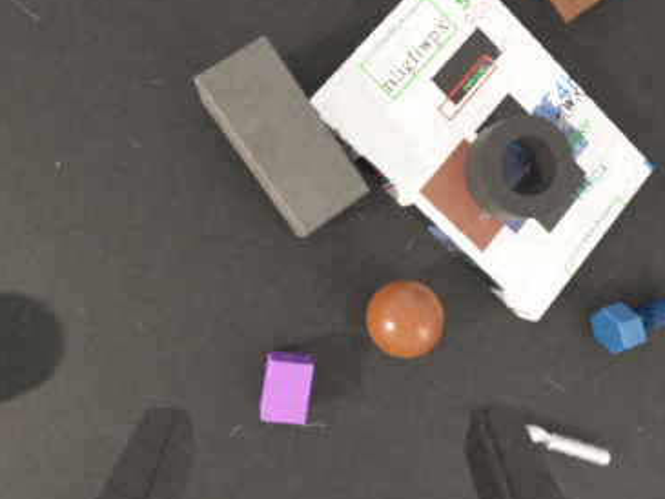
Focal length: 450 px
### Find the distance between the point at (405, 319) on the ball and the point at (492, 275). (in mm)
65 millimeters

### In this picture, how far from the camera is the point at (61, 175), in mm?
223 millimeters

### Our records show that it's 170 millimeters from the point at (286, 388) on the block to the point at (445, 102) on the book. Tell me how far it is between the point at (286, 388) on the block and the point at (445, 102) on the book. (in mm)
170 millimeters

